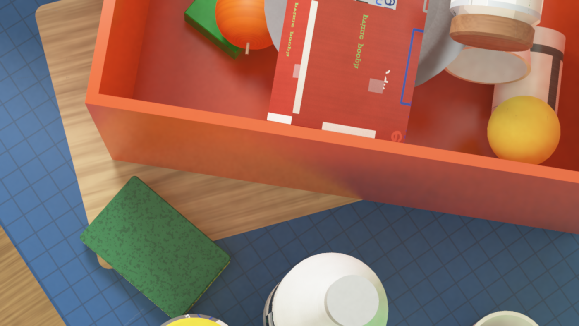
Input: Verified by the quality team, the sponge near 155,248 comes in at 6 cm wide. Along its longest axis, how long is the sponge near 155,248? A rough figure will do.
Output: ~9 cm
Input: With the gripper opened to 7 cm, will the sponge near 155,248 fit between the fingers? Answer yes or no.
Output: yes
